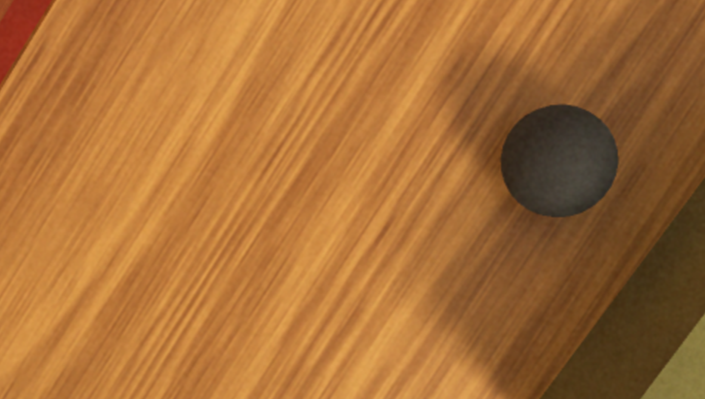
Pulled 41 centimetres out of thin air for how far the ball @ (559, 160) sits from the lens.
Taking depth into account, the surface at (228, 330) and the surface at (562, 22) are 17 centimetres apart.
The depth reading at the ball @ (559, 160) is 31 centimetres.
